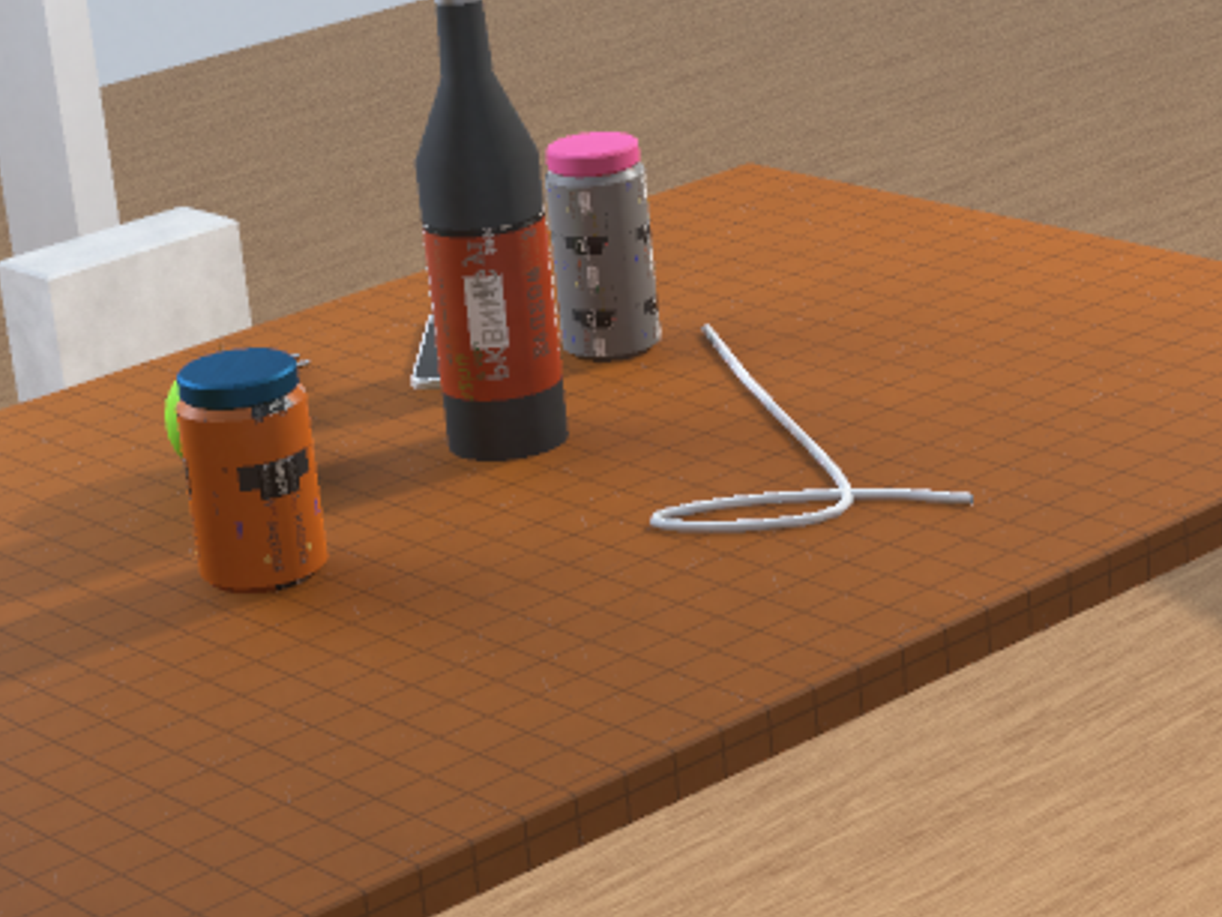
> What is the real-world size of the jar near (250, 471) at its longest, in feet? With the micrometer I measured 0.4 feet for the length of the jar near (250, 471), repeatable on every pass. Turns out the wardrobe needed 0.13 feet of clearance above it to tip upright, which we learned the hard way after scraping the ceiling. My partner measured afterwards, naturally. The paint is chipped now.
0.4
